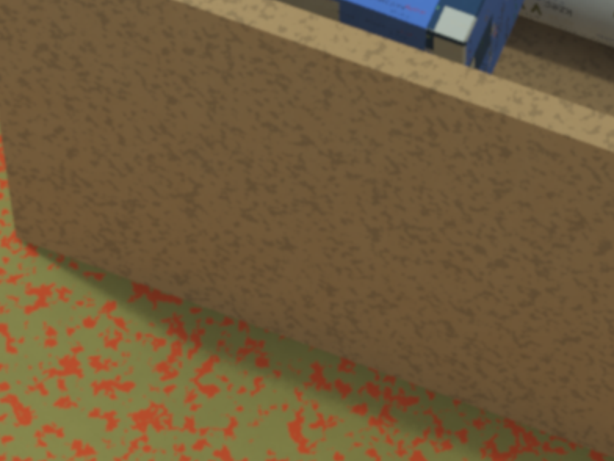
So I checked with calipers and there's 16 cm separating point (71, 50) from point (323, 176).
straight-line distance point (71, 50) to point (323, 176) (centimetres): 16
